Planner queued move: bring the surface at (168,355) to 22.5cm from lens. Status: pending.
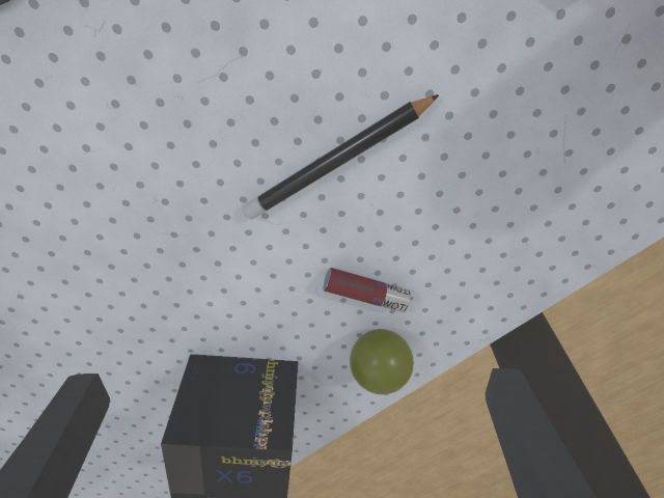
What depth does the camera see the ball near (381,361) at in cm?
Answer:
25.8cm
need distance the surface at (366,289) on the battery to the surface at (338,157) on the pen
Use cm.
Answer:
8.1cm
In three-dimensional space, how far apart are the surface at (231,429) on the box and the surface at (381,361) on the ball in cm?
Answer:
9.5cm
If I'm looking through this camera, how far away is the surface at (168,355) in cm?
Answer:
30.1cm
